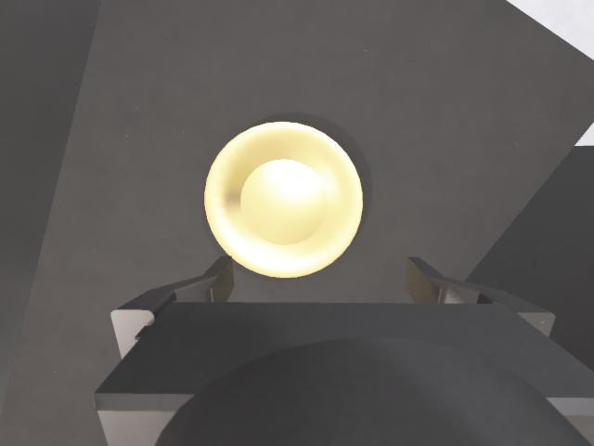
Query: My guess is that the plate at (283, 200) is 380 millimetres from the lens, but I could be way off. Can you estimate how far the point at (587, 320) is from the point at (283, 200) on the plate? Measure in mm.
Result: roughly 518 millimetres
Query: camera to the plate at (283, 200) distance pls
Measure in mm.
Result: roughly 383 millimetres
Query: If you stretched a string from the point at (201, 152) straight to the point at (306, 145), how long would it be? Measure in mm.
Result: roughly 158 millimetres
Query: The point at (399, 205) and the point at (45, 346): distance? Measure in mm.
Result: roughly 705 millimetres
